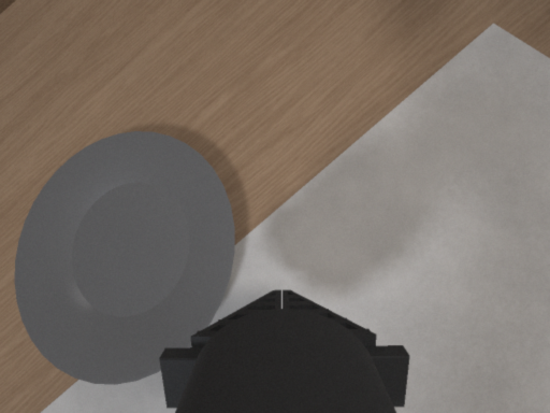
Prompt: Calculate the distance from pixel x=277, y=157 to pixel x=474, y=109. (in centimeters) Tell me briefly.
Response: Roughly 14.6 cm.

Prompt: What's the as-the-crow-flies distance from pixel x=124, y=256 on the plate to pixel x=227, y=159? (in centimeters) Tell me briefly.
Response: They're about 11.4 cm apart.

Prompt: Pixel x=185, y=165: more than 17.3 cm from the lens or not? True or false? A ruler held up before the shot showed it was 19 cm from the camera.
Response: True

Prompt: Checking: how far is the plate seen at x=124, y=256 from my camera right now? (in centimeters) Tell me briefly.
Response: The camera is 19.4 cm from the plate seen at x=124, y=256.

